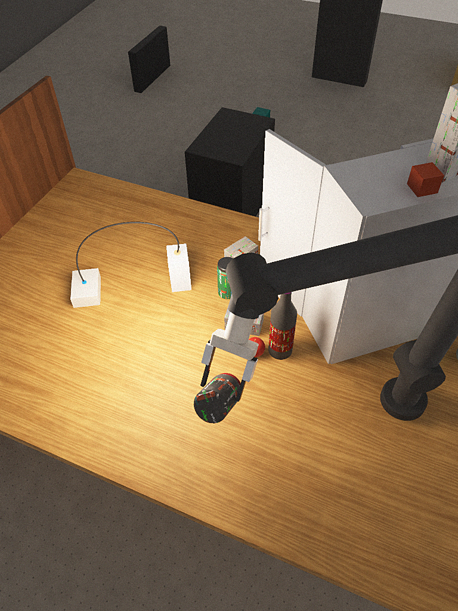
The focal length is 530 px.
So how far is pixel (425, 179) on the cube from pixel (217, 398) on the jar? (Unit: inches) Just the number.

27

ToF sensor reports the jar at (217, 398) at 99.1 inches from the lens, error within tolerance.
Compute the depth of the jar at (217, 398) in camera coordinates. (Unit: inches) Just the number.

99.1

